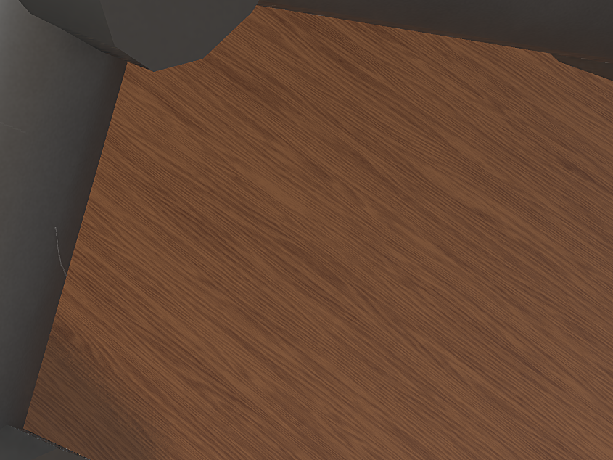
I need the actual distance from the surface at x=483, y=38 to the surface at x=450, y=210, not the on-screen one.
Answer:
1677 mm
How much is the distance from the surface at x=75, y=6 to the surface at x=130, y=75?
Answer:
1951 mm
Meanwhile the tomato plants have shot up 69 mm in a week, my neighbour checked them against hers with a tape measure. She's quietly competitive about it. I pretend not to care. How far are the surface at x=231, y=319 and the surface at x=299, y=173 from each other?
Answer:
181 mm
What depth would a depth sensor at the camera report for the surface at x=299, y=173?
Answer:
2374 mm
